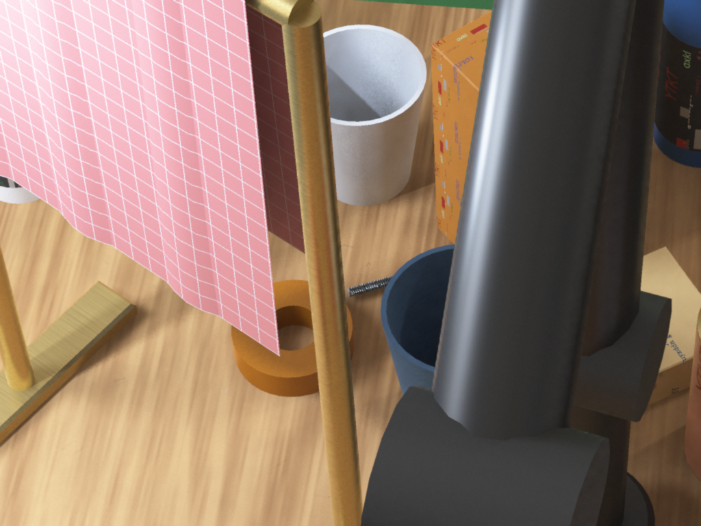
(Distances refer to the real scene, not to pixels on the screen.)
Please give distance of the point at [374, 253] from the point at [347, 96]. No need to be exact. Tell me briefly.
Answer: approx 10 cm
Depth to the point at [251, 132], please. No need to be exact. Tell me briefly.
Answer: About 99 cm from the camera.
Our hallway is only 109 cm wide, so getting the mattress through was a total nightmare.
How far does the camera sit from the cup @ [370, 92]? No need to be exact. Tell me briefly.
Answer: The depth is 147 cm.
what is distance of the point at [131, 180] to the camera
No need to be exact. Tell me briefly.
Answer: I'd say 109 cm.
